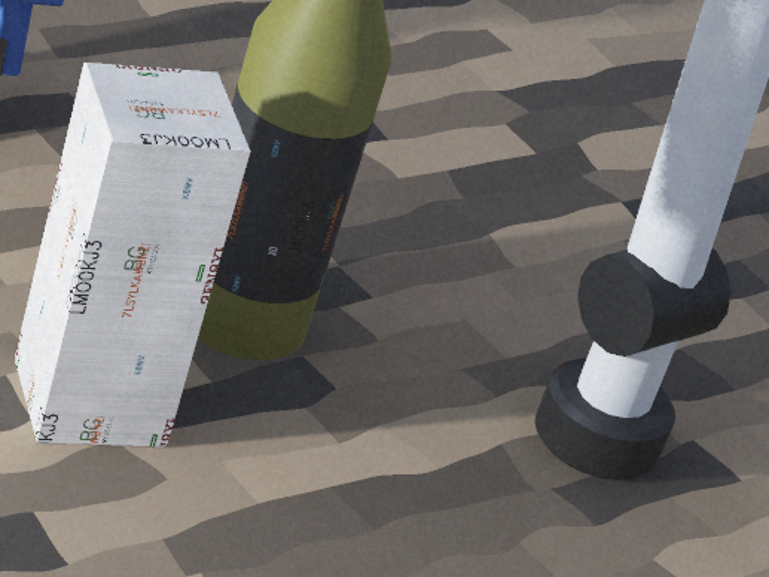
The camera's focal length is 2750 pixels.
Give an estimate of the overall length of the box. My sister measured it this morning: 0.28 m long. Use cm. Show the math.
Real size: about 28.0 cm, as given
There's nothing to calculate: the length is 28.0 cm.
